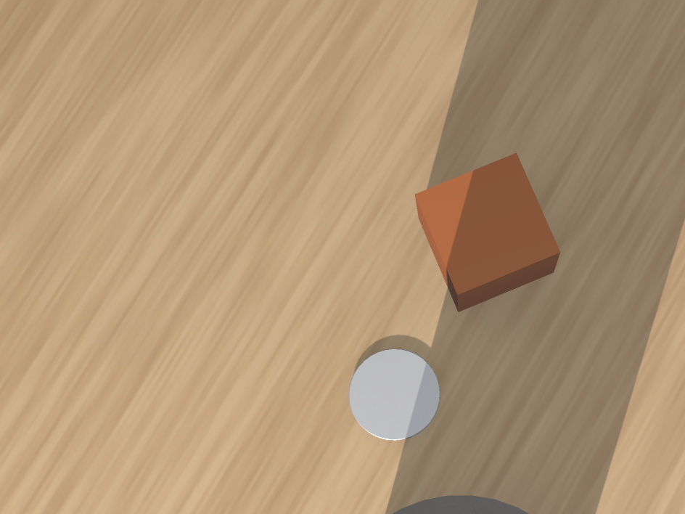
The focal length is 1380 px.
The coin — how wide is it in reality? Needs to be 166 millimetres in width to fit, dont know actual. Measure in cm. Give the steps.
Depth ≈ 38.6 cm
Edges: (362, 427), (426, 362)
Size in pixels = √((426 − 362)² + (427 − 362)²) = 91 px
Real size = depth × size in pixels ÷ focal length = 38.6 × 91 ÷ 1380 = 2.5 cm
